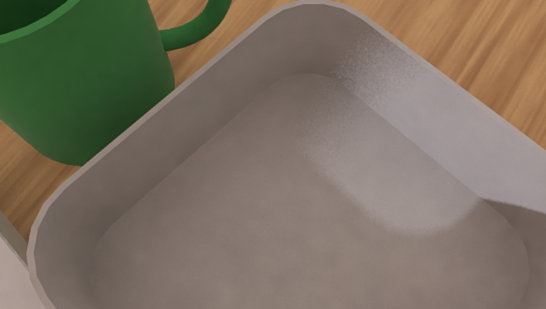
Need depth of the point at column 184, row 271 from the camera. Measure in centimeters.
Estimated at 21.2 cm.
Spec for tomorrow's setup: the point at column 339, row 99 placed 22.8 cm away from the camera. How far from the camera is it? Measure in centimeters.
I'd estimate 24.1 cm.
